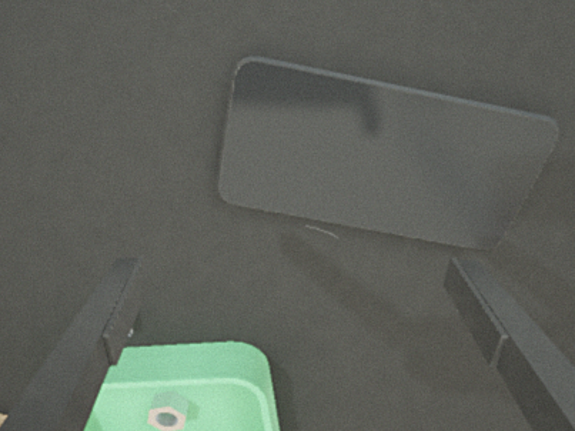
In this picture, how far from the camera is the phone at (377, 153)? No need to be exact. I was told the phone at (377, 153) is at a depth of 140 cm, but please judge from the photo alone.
The camera is 21 cm from the phone at (377, 153).

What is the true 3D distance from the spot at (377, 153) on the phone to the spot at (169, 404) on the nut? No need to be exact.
About 22 cm.

